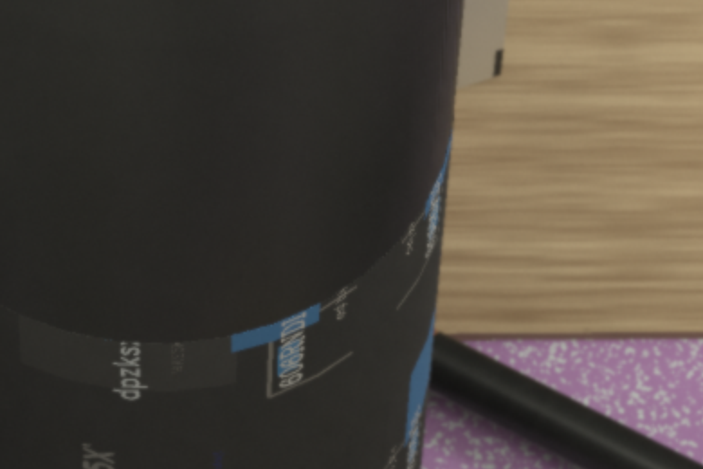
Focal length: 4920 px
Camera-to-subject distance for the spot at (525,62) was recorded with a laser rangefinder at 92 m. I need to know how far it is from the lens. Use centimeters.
92 m can't be right. It looks like about 91.9cm.
